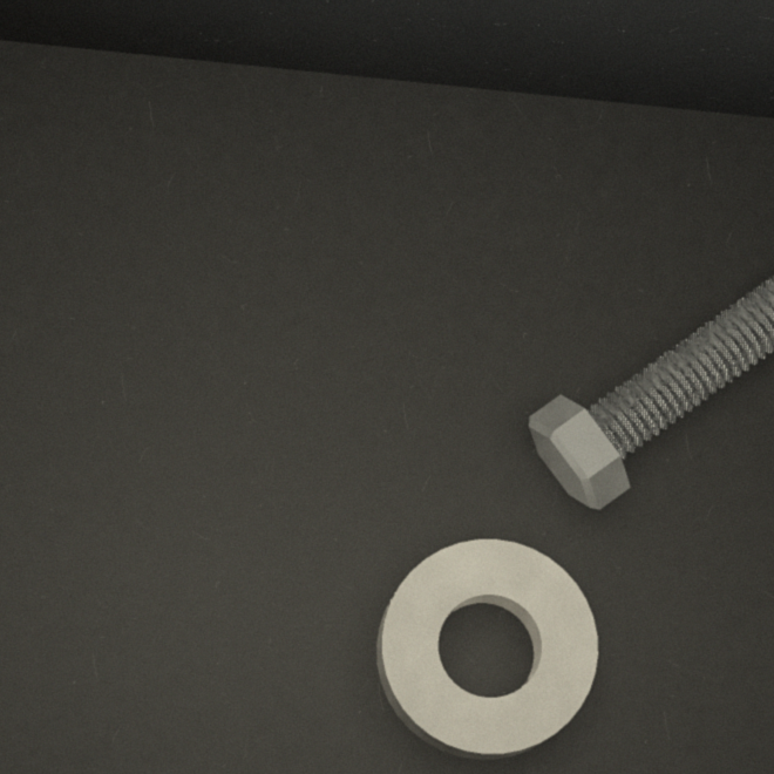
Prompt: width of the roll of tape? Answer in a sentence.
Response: In reality, the roll of tape is 6.8 centimetres wide.

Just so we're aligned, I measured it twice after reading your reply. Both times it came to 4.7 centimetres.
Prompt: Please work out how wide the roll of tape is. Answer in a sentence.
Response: Width-wise, the roll of tape comes in at 4.7 centimetres.

